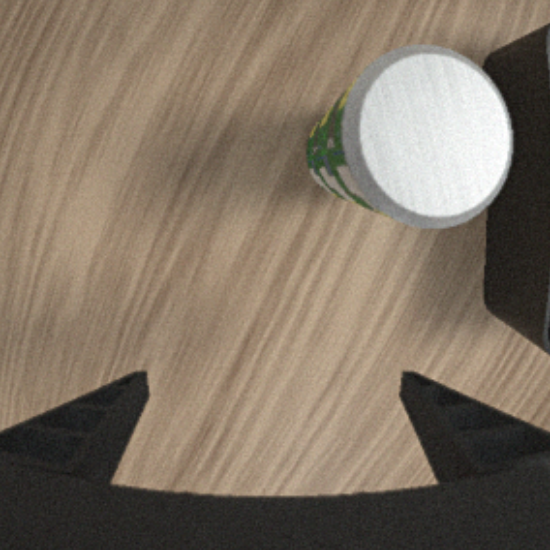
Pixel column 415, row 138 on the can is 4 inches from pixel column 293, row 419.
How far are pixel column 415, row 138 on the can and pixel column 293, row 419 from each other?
4 inches

